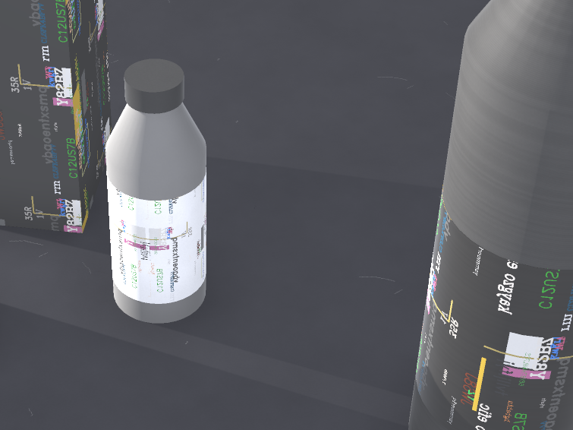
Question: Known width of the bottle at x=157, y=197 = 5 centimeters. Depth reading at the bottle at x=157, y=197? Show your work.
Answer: True size = 5.0 cm (your figure)
Opposite edges: (108, 191), (206, 191)
Size in pixels = 206 − 108 = 98 px
Focal length ≈ 1340 px
Distance from the camera = focal length × true size ÷ size in pixels = 1340 × 5.0 ÷ 98 = 68.4 cm
